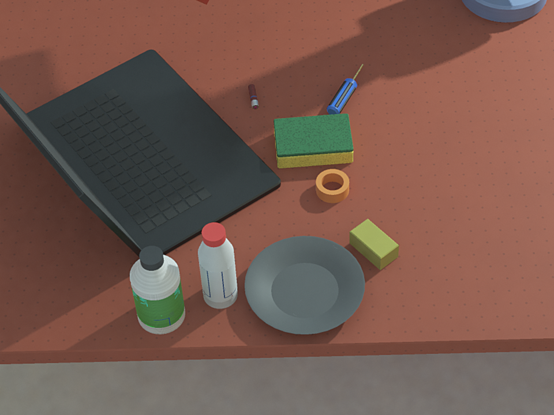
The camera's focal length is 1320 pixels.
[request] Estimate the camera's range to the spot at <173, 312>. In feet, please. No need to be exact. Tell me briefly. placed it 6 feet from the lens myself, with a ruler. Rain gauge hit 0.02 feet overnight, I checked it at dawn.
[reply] According to the information above, 6 feet.
